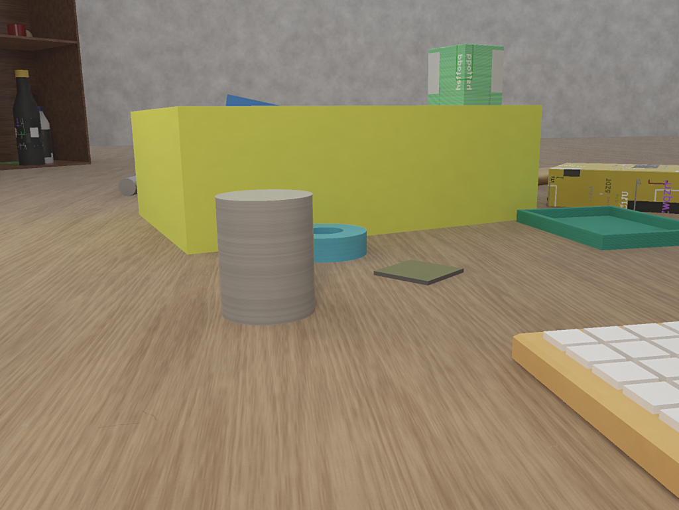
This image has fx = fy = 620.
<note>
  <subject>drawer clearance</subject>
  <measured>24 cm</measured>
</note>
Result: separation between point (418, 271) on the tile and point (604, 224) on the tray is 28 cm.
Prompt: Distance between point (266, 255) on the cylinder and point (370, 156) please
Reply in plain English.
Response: The Euclidean distance from point (266, 255) on the cylinder to point (370, 156) measures 27.4 cm.

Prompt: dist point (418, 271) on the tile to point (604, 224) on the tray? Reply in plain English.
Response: In the real scene, point (418, 271) on the tile and point (604, 224) on the tray are separated by 28 cm, point to point.

